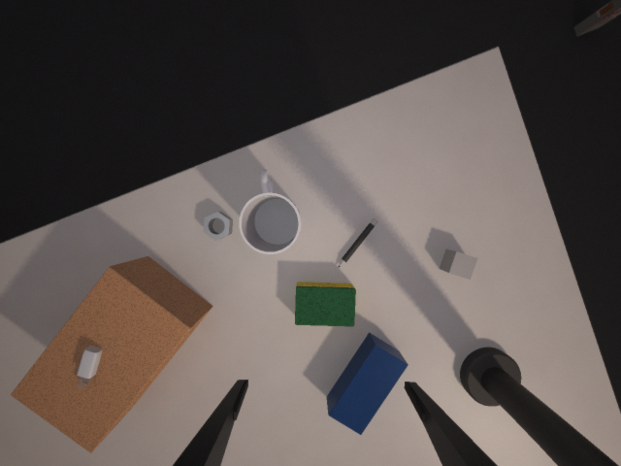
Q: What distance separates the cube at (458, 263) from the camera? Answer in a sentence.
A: The depth is 44.4 centimetres.
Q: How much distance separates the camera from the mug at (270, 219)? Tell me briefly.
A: Looks like 46.7 centimetres.
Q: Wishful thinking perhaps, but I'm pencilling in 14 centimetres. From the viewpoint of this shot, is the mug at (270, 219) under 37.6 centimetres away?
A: no
